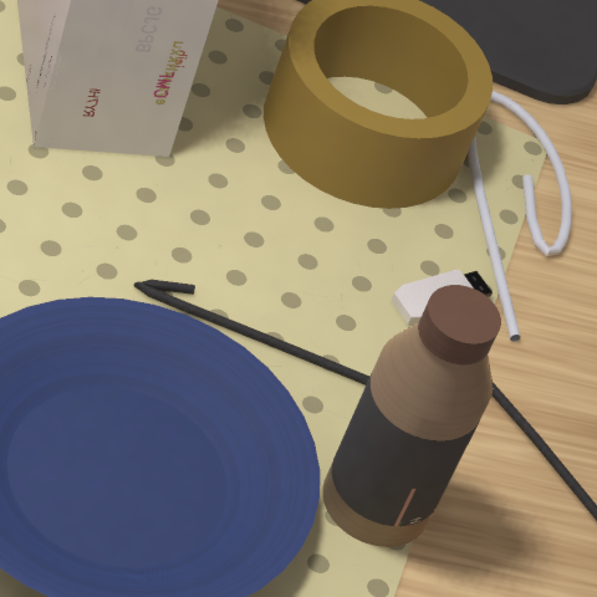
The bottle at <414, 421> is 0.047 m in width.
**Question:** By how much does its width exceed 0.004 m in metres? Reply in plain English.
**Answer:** That comes to 0.043 m.

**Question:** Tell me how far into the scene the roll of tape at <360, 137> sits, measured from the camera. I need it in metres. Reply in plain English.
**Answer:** It's 1.129 m away.

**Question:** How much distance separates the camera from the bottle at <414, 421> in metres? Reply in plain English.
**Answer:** That's 0.969 m.

